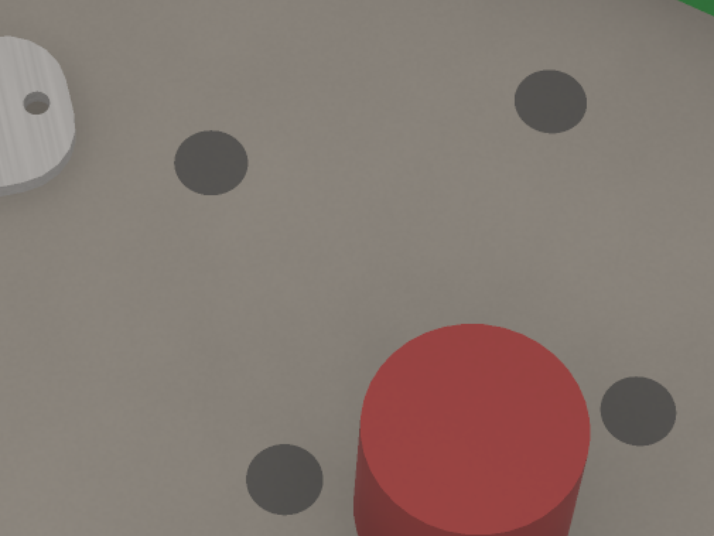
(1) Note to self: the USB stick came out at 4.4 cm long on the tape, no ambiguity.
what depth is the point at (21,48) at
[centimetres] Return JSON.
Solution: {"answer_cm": 48.8}
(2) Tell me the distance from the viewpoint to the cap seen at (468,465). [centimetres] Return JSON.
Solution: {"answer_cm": 43.2}
